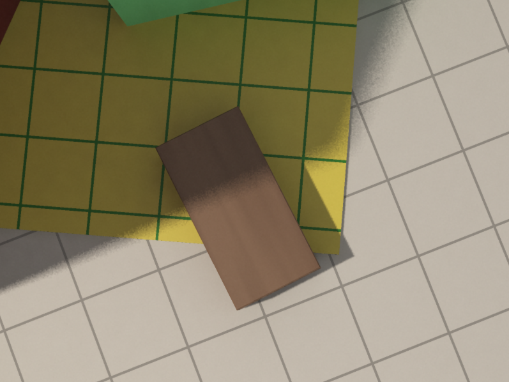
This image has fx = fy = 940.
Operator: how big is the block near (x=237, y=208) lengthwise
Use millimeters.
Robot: approximately 56 millimeters
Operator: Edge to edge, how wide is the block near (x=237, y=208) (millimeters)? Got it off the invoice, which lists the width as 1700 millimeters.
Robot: About 28 millimeters, going by the photo. Is 1700 millimeters a typo?
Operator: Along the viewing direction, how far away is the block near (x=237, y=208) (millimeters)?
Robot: approximately 288 millimeters
